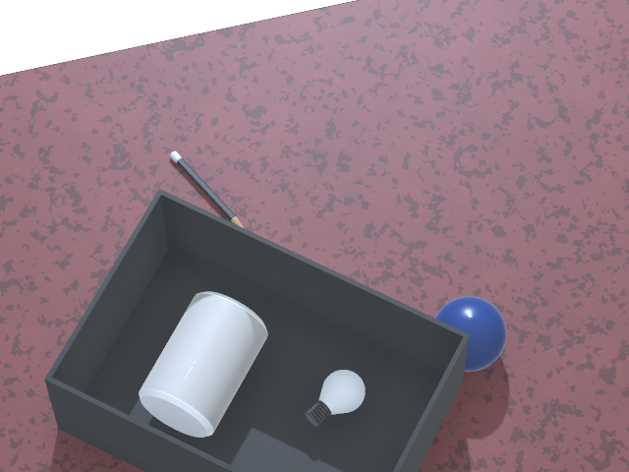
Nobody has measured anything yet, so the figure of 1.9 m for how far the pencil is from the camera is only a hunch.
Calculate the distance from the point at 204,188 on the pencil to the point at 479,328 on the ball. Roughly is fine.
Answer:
roughly 0.3 m
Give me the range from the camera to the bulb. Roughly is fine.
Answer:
roughly 2 m
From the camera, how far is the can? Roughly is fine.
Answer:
roughly 2 m
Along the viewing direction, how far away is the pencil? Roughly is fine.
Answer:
roughly 2.1 m
